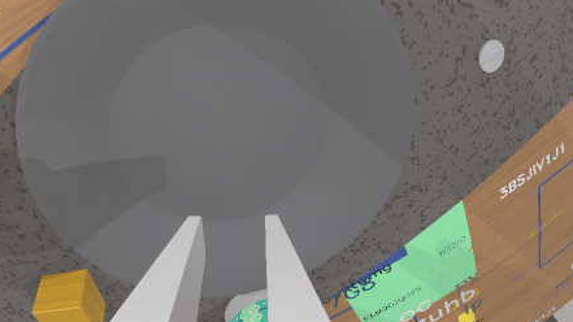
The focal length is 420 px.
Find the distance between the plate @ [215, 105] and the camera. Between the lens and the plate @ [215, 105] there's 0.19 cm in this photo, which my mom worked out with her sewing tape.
Roughly 20.1 cm. The 0.19 cm figure must have the wrong number or unit.
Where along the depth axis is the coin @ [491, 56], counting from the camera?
About 23.1 cm from the camera.
